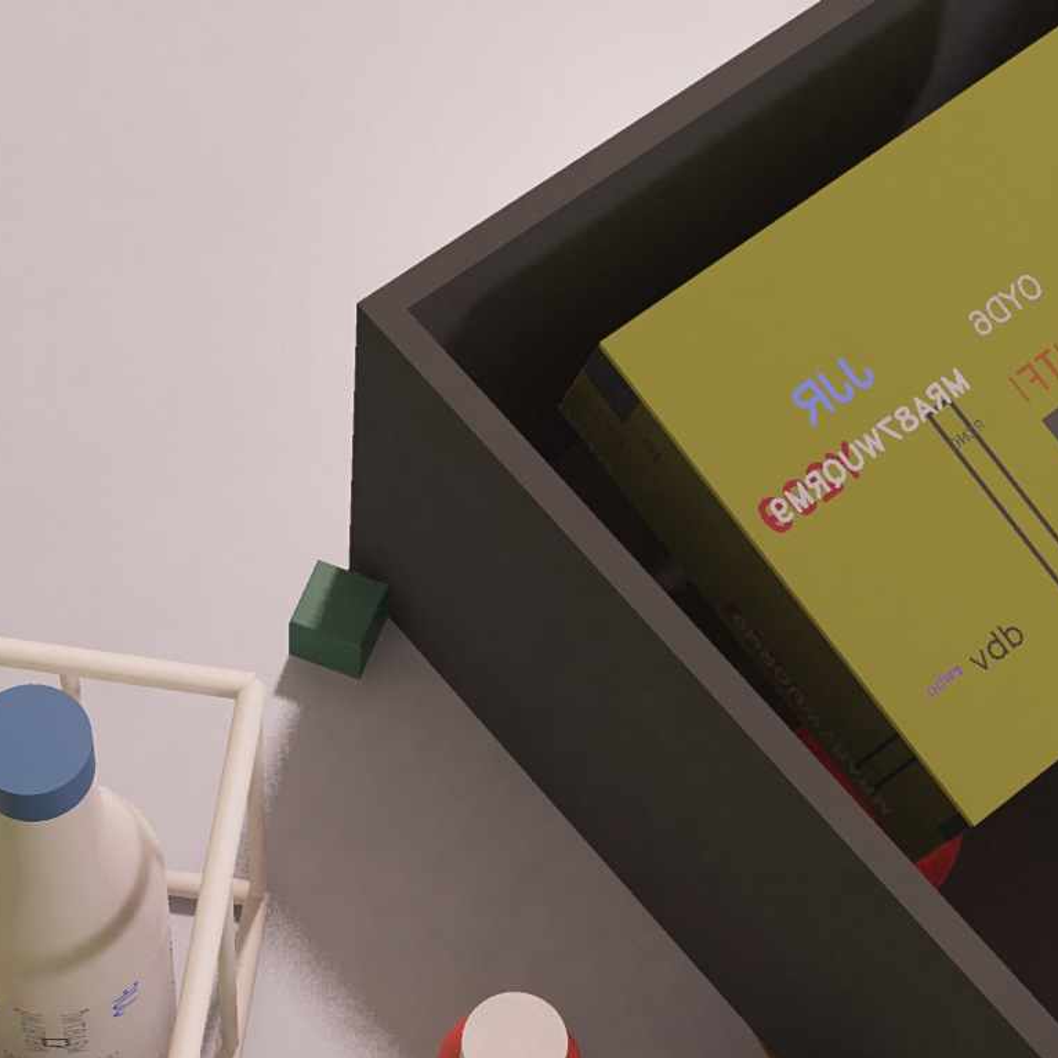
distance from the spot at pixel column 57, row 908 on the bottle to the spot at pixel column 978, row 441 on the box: 30.5 cm
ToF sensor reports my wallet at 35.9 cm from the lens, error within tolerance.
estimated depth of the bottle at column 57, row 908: 92.5 cm
